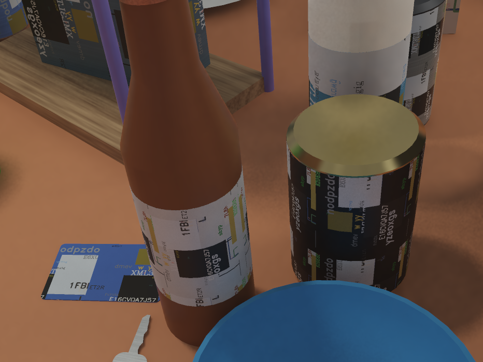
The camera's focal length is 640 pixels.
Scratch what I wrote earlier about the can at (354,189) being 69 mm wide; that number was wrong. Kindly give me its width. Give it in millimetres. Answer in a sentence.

That'd be about 70 mm.

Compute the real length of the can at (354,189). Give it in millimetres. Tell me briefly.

About 110 mm.

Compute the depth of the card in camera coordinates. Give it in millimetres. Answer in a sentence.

It's about 452 mm away.

